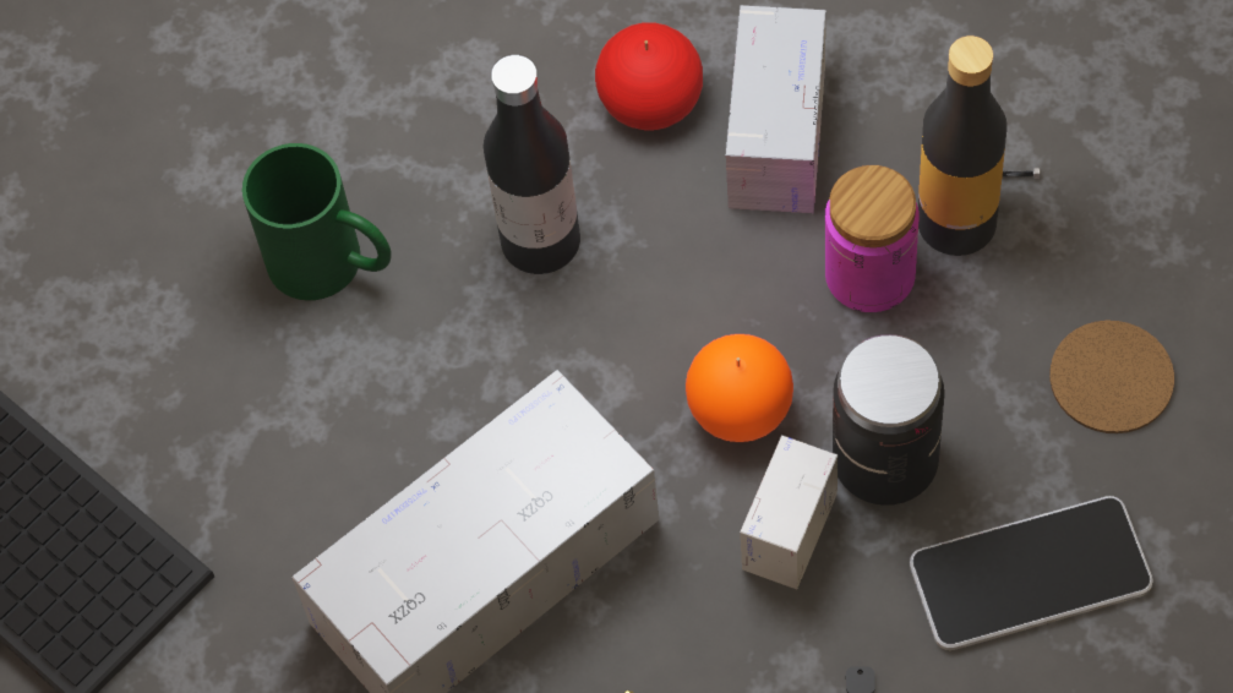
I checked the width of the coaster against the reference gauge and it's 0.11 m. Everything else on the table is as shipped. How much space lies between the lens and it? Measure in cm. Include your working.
Actual span ≈ 11.0 cm (as stated)
Endpoints: (1049, 377), (1173, 377)
Span in pixels = 1173 − 1049 = 124 px
Focal length ≈ 2980 px
Depth = focal length × actual span / span in pixels = 2980 × 11.0 / 124 = 264.4 cm
